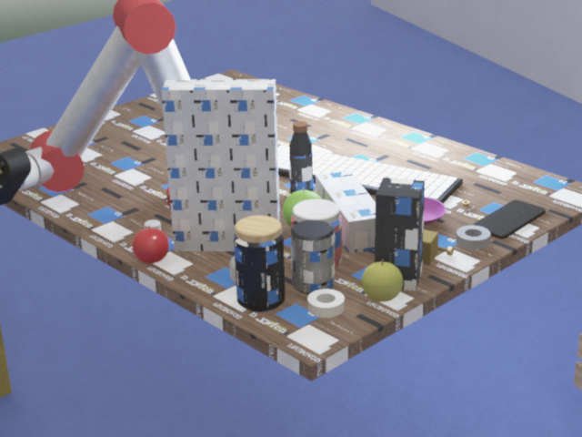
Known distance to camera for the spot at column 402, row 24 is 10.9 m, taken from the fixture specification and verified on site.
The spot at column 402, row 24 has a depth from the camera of 10.9 m.
